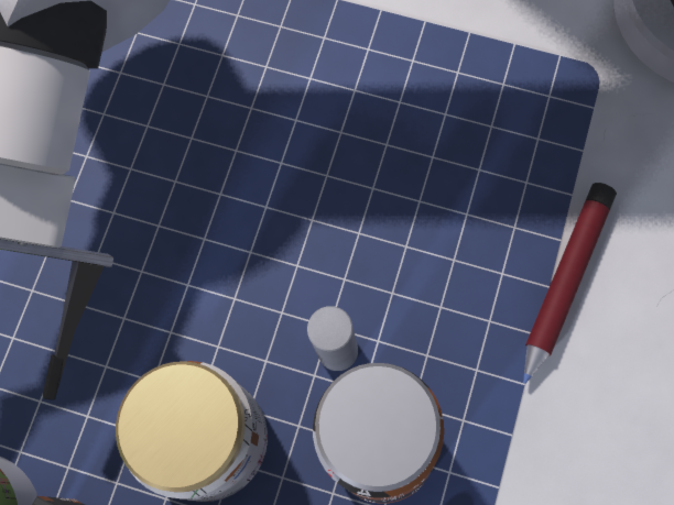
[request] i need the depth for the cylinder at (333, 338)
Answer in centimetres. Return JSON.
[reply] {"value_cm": 58.3}
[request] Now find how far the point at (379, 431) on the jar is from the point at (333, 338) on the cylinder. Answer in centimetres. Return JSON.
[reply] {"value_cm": 9.4}
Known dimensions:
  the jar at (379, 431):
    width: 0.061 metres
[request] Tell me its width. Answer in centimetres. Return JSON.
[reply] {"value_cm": 6.1}
